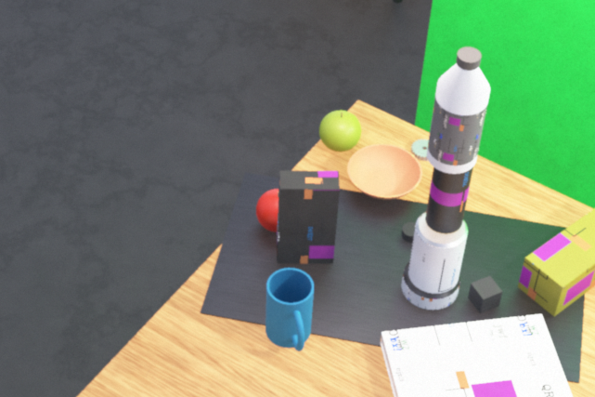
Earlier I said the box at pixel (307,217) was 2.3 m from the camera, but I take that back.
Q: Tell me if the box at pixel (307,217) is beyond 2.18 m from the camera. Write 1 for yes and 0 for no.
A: 0
